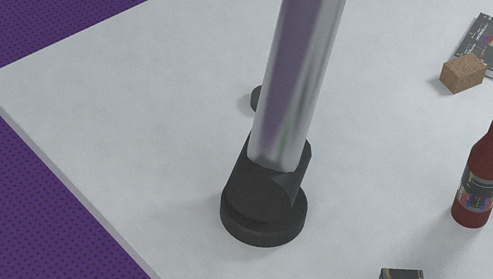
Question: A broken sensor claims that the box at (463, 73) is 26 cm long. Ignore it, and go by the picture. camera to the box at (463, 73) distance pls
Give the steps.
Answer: Real span ~ 7.9 cm
Endpoints: (441, 81), (484, 64)
Span in pixels = sqrt((484 - 441)**2 + (81 - 64)**2) = 46 px
Focal length ~ 1140 px
Depth = focal length * real span / span in pixels = 1140 * 7.9 / 46 = 195.8 cm
